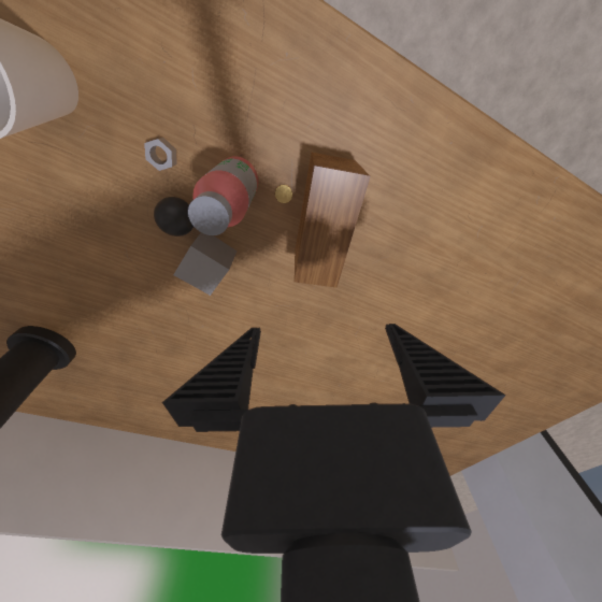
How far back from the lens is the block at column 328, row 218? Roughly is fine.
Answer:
approx. 24 centimetres
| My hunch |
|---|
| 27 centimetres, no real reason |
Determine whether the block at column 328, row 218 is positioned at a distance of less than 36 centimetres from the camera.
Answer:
yep
